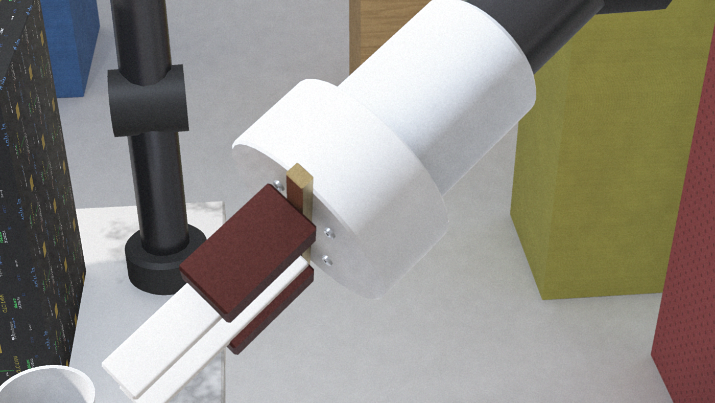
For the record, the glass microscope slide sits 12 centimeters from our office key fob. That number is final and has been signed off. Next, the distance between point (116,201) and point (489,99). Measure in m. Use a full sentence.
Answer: The vector from point (116,201) to point (489,99) has a length of 2.233 m.
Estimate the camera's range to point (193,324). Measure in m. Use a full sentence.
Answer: Relative to the camera, point (193,324) sits at a depth of 0.388 m.
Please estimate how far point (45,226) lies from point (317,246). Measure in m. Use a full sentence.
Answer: A string stretched from point (45,226) to point (317,246) would measure 0.455 m.
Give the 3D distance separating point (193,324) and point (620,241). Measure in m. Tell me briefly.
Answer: Straight-line distance, point (193,324) to point (620,241): 1.901 m.
